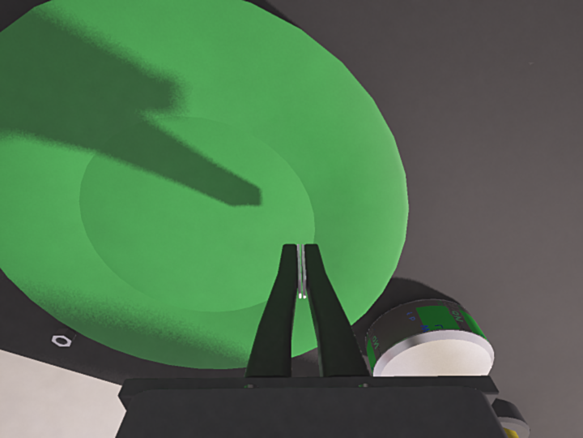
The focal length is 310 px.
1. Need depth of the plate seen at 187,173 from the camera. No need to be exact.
17 centimetres
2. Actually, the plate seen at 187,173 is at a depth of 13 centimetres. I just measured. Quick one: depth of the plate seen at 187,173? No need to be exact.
13 centimetres
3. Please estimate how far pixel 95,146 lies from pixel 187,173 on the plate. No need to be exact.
4 centimetres
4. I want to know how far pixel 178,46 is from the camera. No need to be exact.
10 centimetres
